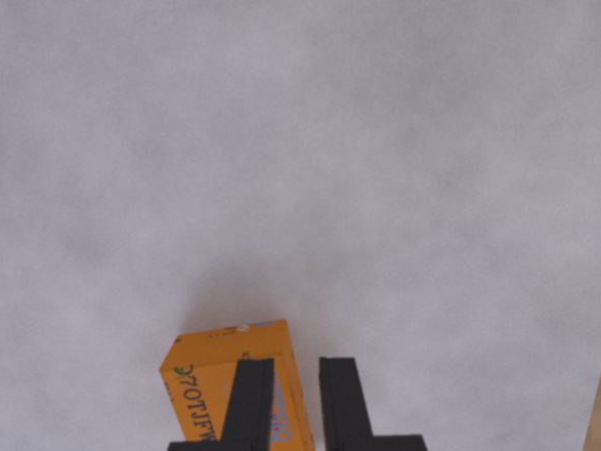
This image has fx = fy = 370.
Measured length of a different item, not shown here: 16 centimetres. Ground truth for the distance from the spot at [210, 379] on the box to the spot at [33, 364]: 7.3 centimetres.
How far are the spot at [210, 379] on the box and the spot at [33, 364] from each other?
7.3 centimetres
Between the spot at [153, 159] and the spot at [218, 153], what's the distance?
around 2 centimetres
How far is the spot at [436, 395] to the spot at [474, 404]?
around 1.6 centimetres
